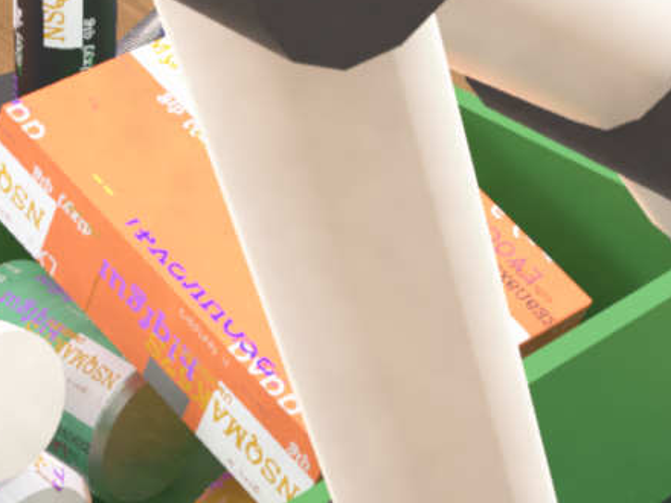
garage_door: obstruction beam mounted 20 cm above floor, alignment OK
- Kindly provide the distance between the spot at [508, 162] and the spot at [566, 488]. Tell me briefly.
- Straight line: 18.9 cm.
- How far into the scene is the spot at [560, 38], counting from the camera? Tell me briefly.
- Around 71 cm.
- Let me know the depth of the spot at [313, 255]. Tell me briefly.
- Looks like 64.6 cm.
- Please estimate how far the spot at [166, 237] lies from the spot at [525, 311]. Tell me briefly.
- About 15.8 cm, straight-line.
